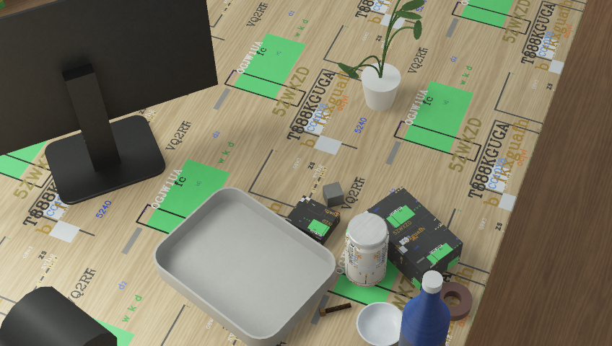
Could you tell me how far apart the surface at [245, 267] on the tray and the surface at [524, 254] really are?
3.7 ft
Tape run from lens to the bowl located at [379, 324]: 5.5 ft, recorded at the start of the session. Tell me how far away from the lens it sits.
5.5 ft
